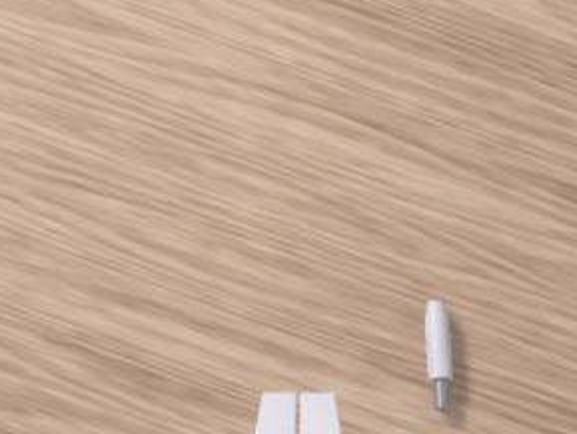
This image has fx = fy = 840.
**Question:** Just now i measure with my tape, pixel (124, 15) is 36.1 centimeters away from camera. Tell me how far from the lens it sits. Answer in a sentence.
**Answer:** The distance between the lens and pixel (124, 15) is 36.1 centimeters.

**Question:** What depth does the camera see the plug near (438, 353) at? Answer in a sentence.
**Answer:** The plug near (438, 353) has a depth from the camera of 31 centimeters.

